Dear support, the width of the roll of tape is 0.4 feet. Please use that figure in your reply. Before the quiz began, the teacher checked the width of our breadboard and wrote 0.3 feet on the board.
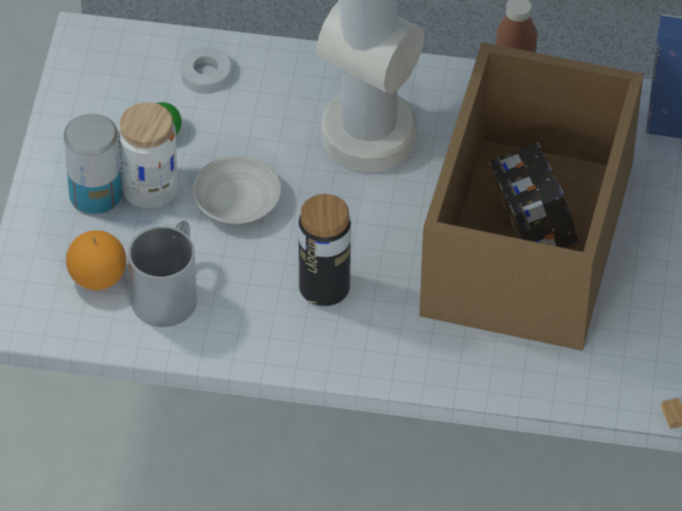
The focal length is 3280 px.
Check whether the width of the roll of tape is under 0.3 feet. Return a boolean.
False
